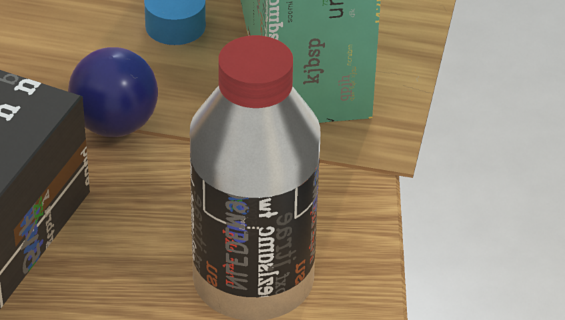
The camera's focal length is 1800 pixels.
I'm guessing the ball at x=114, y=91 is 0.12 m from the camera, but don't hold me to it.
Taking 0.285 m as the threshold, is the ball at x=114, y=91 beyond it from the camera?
yes
